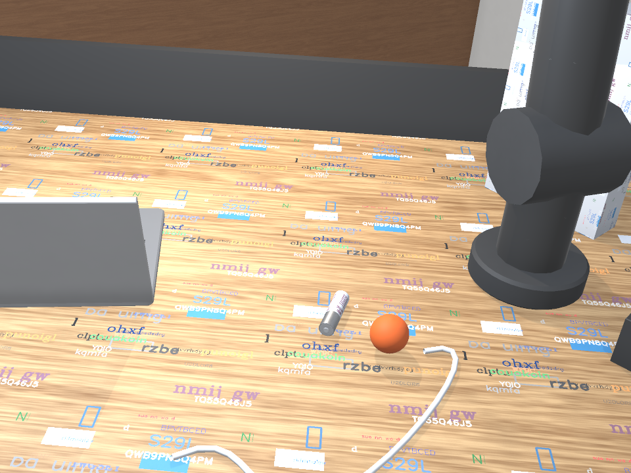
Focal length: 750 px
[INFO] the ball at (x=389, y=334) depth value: 79.7 cm.
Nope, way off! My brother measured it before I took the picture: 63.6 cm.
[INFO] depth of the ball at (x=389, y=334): 63.6 cm.
